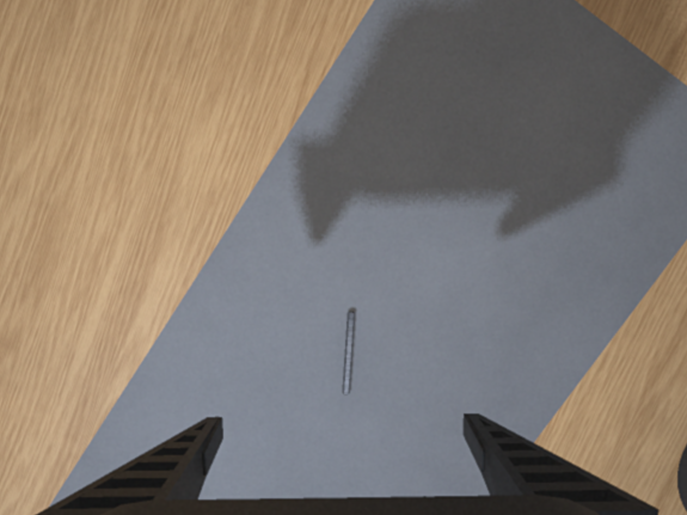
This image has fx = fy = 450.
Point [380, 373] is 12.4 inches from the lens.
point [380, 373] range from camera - 12.4 inches
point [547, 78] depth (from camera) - 11.4 inches
